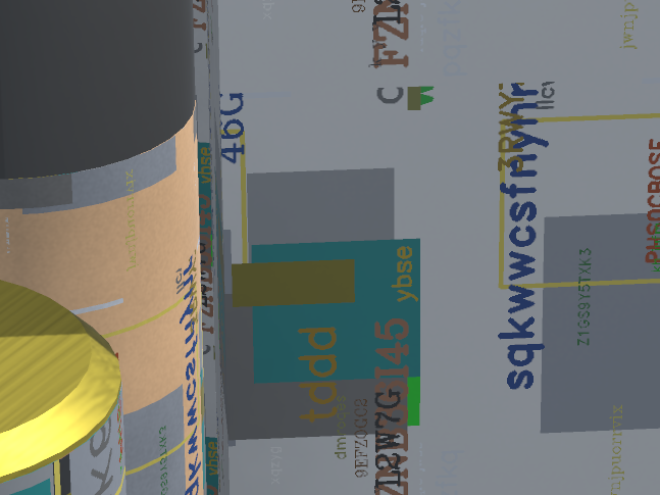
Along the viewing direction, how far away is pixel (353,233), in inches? I'd say 21 inches.
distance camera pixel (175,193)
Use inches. Roughly 23.8 inches from the viewpoint.
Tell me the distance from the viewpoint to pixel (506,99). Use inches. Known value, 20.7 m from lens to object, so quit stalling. I think there's been a mix-up: it looks like 20.7 inches, not 20.7 m.
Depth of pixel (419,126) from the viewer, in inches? The depth is 20.8 inches.
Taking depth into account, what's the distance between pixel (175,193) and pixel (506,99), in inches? The distance is about 3.7 inches.
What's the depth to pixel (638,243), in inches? It's about 21.2 inches away.
